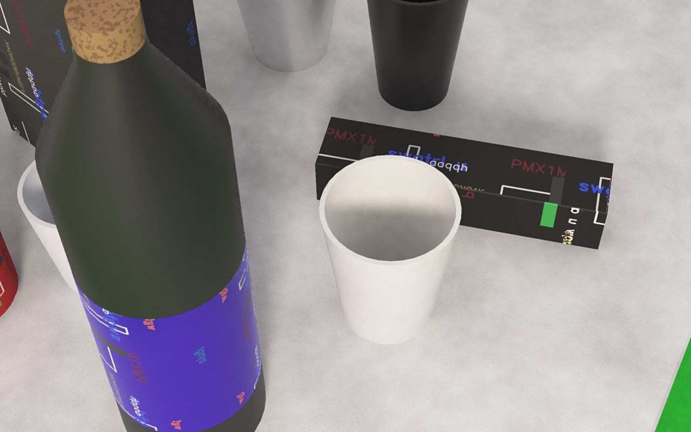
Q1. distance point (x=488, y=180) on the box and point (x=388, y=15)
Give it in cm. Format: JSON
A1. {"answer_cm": 13}

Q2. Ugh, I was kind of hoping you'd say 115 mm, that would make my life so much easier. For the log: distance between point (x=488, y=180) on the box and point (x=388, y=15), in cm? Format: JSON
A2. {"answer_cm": 13}

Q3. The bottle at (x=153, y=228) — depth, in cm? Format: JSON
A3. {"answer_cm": 49.2}

